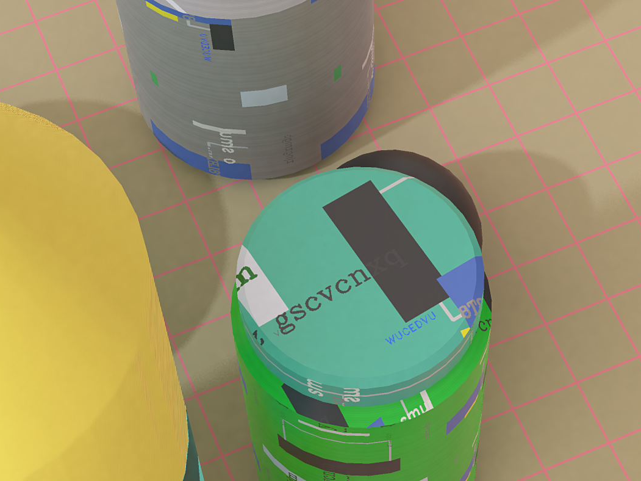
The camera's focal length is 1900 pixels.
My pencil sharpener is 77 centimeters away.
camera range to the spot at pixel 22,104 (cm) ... 65.5
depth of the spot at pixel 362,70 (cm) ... 61.6
